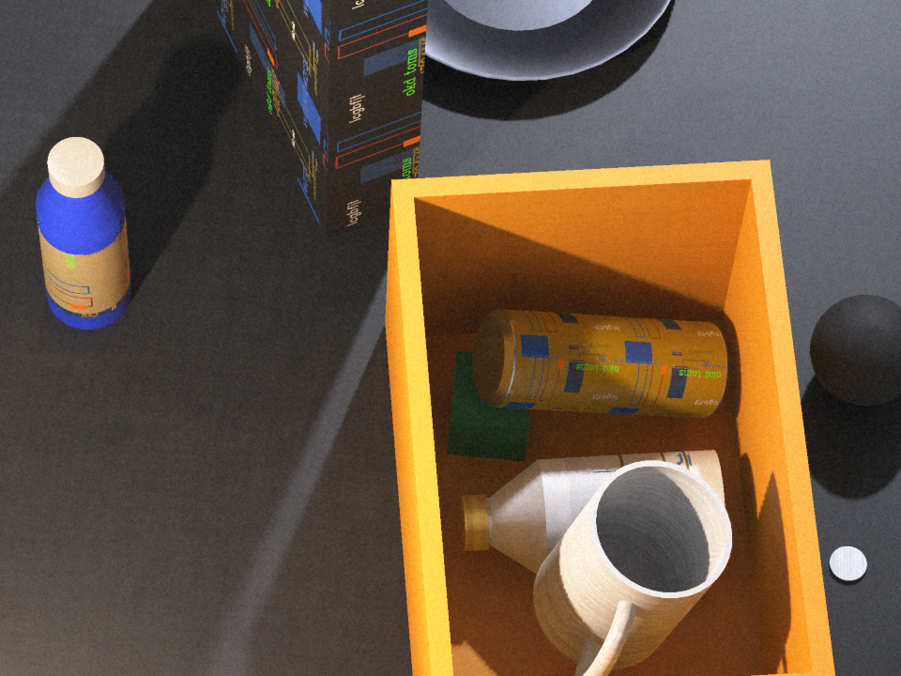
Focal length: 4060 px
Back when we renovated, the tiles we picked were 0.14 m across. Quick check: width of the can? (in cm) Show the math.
Depth ~ 219.9 cm
Edges: (598, 412), (604, 316)
Apparent size = sqrt((604 - 598)**2 + (412 - 316)**2) = 96 px
Physical size = depth * apparent size / focal length = 219.9 * 96 / 4060 = 5.2 cm
